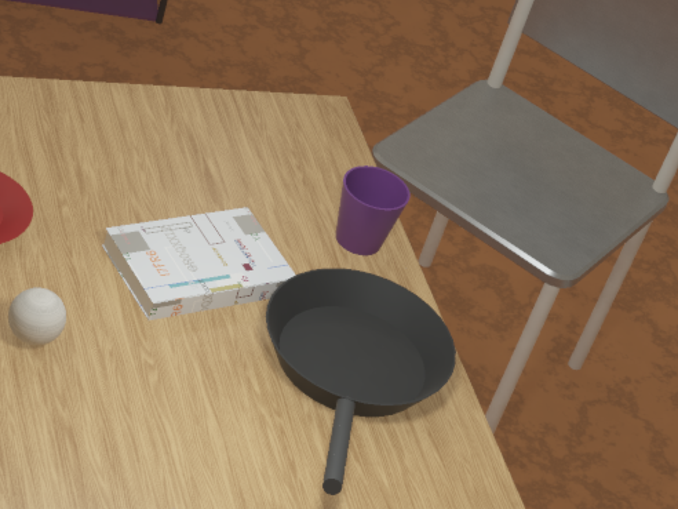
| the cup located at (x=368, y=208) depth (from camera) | 2.35 meters. |
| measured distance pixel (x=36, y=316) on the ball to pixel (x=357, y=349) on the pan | 0.41 meters. |
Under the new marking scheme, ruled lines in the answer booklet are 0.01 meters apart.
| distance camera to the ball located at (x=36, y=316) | 2.08 meters. |
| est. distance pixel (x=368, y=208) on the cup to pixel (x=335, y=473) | 0.47 meters. |
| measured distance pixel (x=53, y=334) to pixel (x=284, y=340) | 0.3 meters. |
